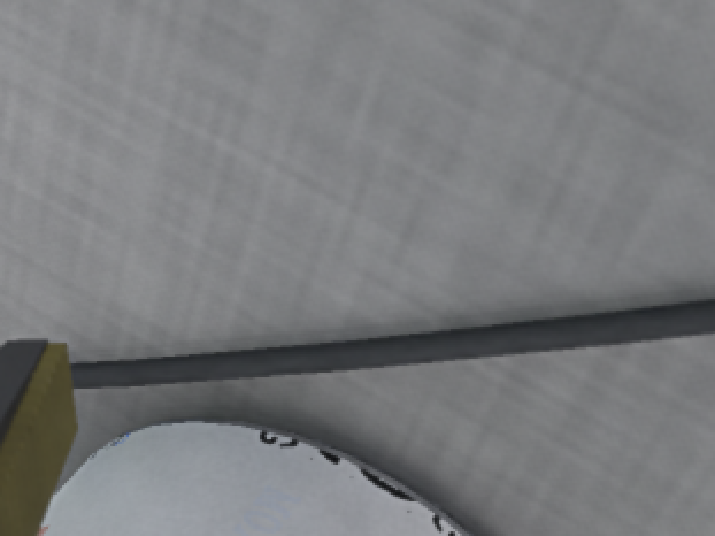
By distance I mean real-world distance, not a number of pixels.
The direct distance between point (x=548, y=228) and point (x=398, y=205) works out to 1.8 cm.
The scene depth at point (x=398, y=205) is 15.8 cm.
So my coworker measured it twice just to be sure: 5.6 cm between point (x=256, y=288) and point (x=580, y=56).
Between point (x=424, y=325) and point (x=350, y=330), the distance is 1 cm.
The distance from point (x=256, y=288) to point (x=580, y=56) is 5.6 cm.
